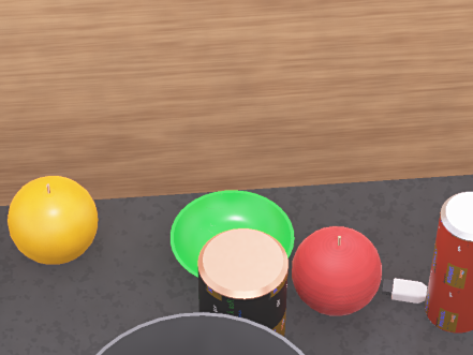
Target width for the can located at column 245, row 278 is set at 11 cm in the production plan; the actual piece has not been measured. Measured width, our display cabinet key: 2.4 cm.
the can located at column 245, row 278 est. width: 7.1 cm
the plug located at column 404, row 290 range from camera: 130.8 cm
